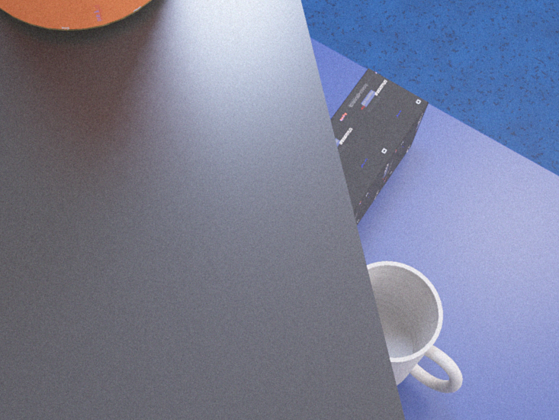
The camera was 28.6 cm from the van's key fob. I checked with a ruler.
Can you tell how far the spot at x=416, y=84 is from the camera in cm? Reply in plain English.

I'd say 169.2 cm.

